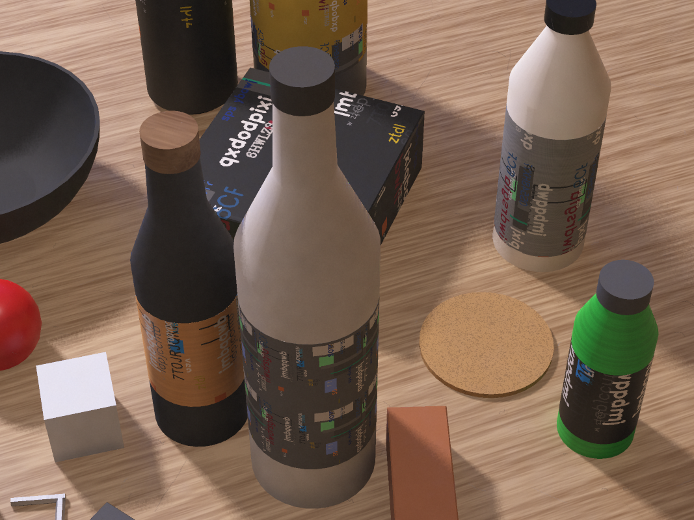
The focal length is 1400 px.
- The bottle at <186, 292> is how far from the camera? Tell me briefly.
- Maybe 76.2 centimeters.
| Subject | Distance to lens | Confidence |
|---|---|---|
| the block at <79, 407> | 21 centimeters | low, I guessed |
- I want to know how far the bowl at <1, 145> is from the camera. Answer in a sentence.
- I'd say 104.4 centimeters.
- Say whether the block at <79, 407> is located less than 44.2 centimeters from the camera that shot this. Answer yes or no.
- no
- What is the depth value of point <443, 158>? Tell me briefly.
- About 104.5 centimeters.
